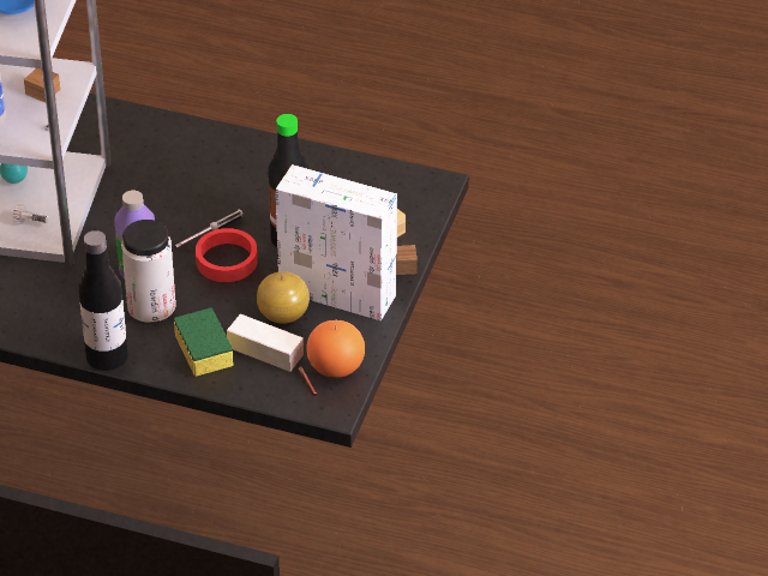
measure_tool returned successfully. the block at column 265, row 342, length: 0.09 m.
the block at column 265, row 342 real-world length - 0.09 m
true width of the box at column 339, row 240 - 0.14 m
